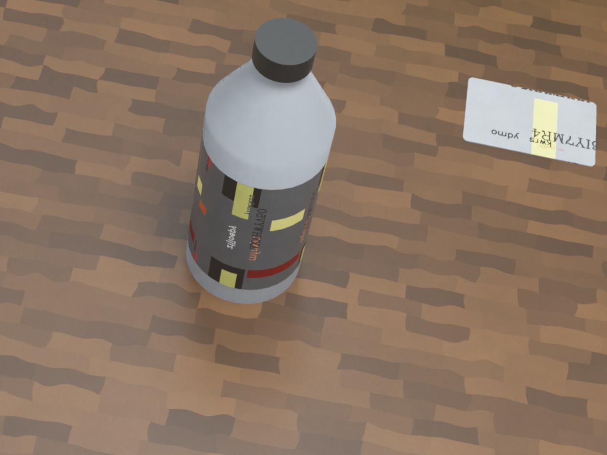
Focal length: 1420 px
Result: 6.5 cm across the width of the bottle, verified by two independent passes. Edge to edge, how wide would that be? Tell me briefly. Edge to edge, the bottle spans 6.5 cm.
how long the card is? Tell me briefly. The overall length of the card works out to 8.6 cm.
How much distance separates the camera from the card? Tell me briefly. Along the camera's viewing axis, the card is 91.6 cm out.
